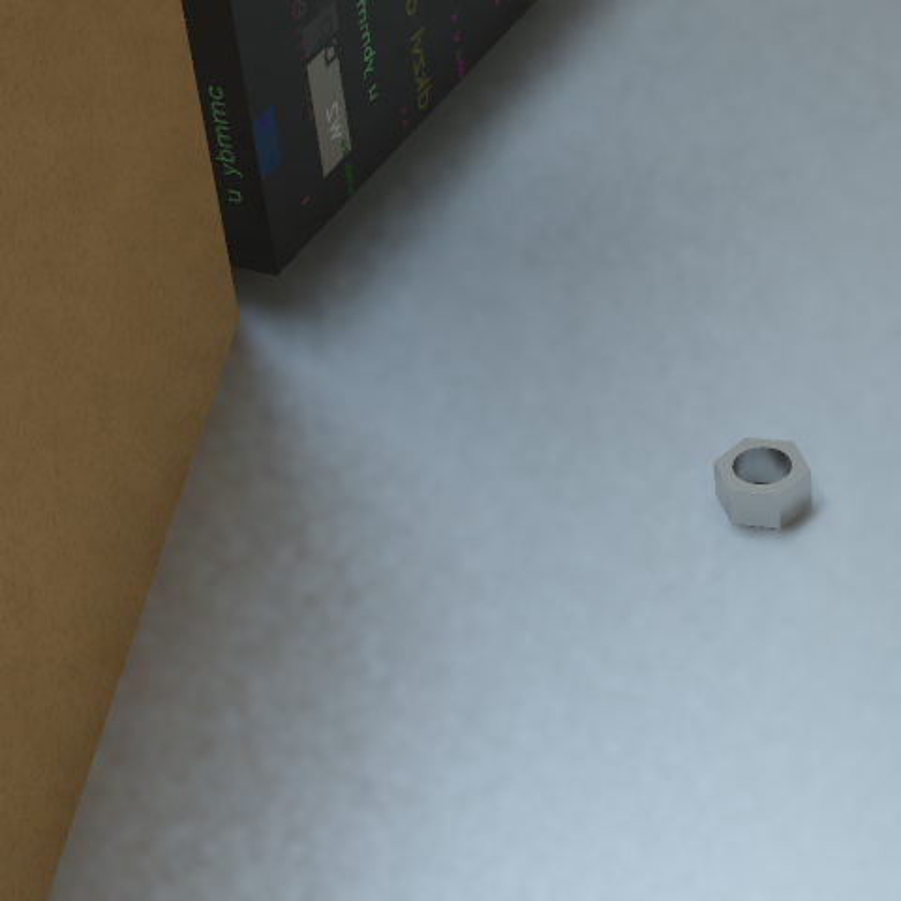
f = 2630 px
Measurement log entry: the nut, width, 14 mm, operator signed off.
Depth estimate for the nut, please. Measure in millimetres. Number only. 401
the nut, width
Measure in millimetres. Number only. 14
